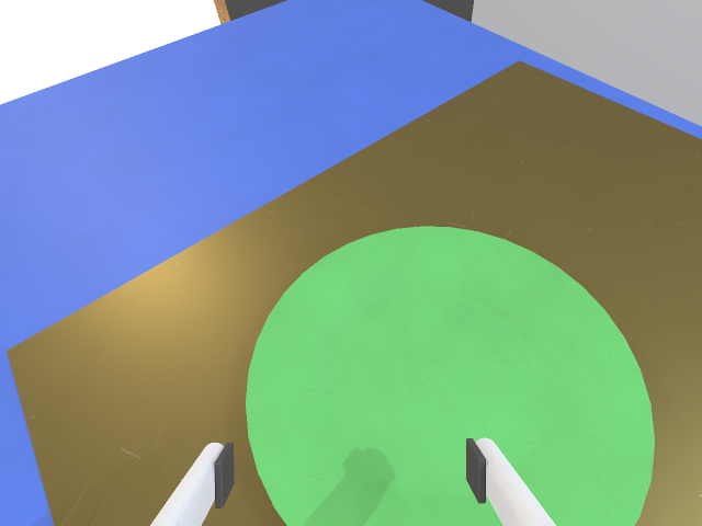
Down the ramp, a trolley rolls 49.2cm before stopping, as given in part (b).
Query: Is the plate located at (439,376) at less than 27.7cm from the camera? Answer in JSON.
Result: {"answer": true}
